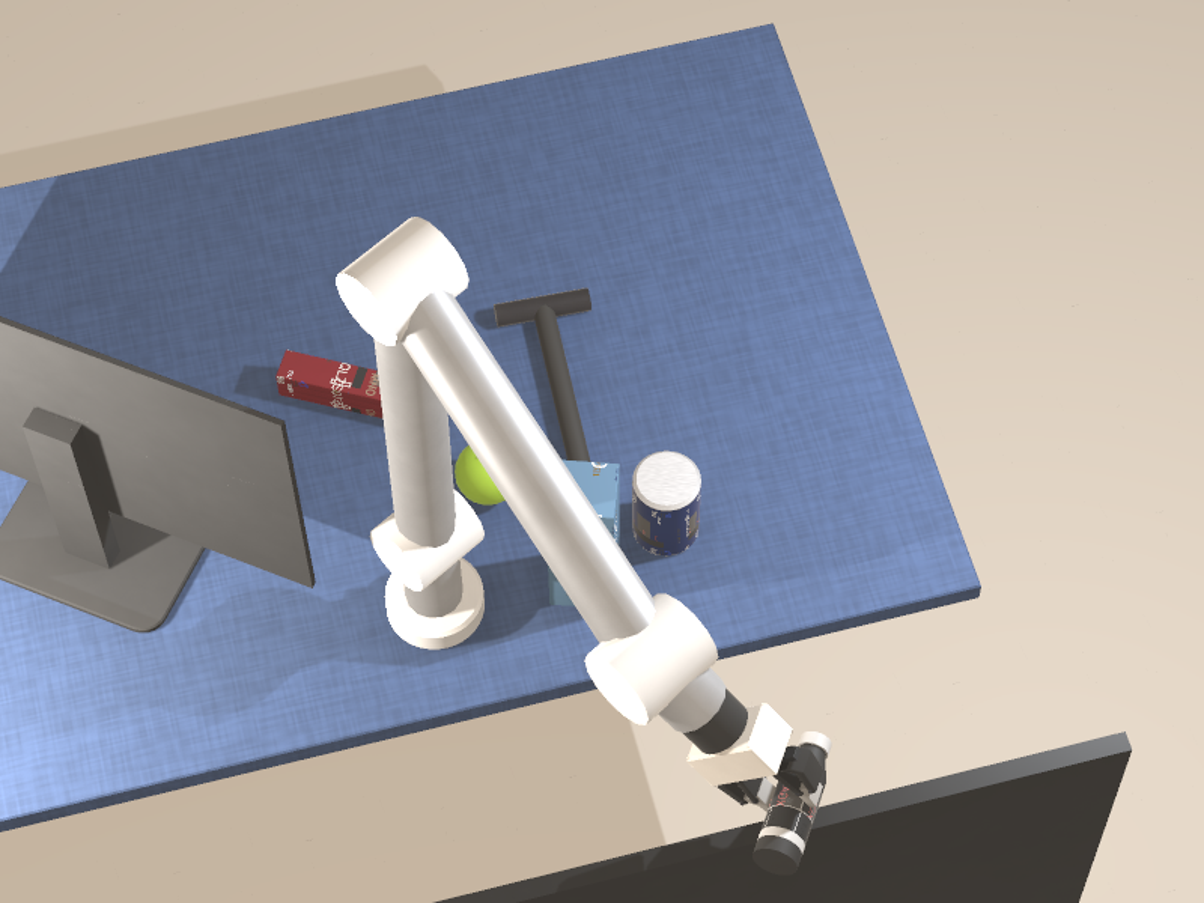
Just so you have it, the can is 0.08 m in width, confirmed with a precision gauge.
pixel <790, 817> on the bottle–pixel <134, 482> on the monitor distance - 0.92 m
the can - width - 0.08 m
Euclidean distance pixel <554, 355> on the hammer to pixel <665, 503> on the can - 0.32 m
